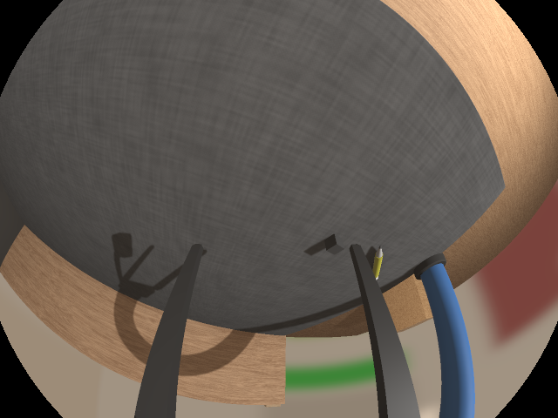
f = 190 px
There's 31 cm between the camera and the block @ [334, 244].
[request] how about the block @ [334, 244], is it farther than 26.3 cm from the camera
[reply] Yes
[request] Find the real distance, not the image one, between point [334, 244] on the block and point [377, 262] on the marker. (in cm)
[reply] 14.8
